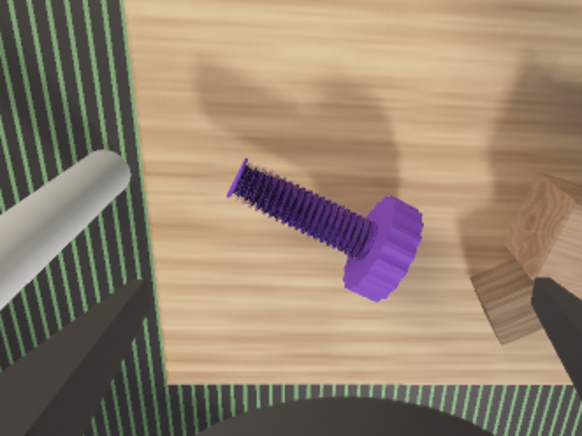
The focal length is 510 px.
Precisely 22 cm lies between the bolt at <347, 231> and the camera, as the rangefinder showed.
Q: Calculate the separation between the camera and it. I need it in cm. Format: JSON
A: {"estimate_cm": 22}
